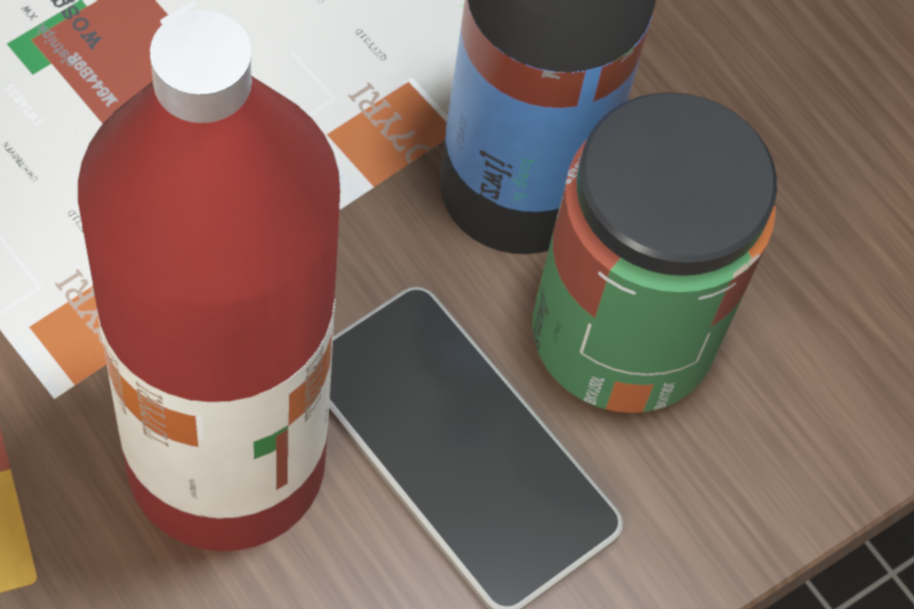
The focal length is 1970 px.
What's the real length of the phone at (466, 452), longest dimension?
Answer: 14.9 centimeters
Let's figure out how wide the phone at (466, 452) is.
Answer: 7.3 centimeters
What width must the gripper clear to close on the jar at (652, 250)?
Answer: 8.2 centimeters
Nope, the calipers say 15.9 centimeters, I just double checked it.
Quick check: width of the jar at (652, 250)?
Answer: 15.9 centimeters
